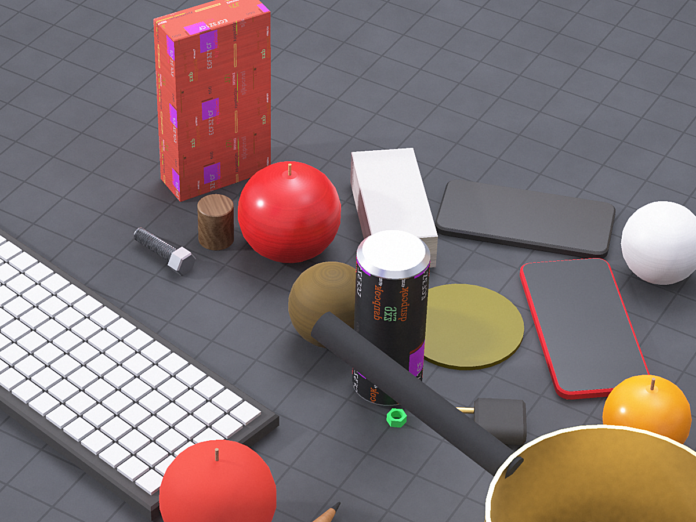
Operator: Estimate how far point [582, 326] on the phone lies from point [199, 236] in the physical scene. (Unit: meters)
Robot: 0.32 meters.
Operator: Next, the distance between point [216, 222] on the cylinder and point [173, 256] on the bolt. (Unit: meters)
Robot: 0.04 meters.
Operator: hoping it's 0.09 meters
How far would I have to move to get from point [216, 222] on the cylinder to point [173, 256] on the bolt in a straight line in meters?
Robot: 0.04 meters.
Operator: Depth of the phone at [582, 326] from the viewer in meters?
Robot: 1.56 meters.
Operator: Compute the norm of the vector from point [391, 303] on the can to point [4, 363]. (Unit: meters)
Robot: 0.3 meters.
